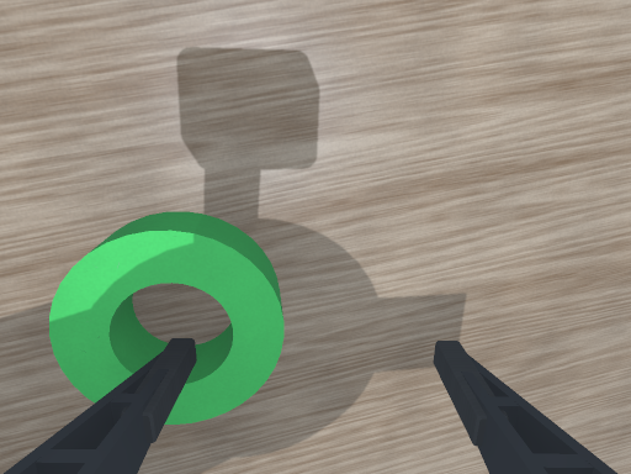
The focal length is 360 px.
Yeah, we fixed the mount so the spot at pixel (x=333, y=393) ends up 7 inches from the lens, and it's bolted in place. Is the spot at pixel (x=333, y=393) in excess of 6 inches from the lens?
yes
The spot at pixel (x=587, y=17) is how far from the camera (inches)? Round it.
5 inches
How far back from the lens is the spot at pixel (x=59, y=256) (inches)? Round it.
5 inches
